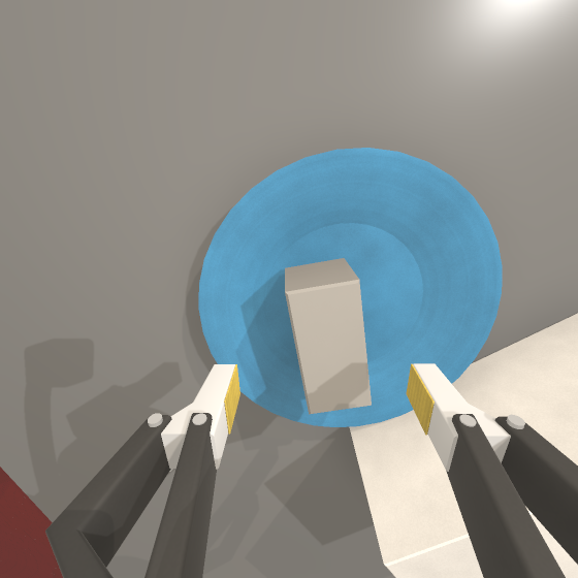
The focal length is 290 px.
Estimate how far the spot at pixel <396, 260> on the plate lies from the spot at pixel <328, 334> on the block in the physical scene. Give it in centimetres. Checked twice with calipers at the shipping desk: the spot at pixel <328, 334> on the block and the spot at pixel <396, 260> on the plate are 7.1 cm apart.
7.1 cm
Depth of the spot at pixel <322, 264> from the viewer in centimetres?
17.3 cm
